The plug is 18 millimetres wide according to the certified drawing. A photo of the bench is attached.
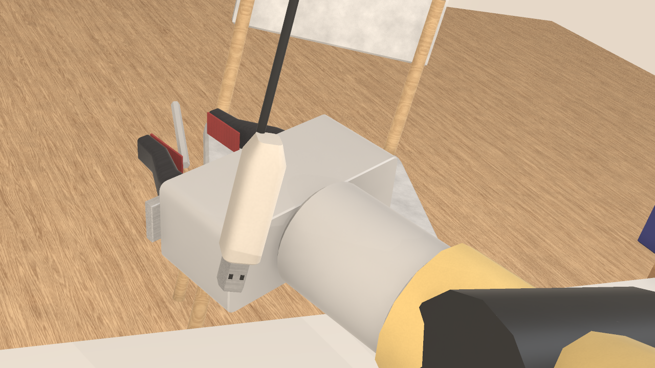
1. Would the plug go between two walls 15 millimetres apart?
no
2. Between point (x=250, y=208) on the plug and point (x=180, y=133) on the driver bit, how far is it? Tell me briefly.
349 millimetres
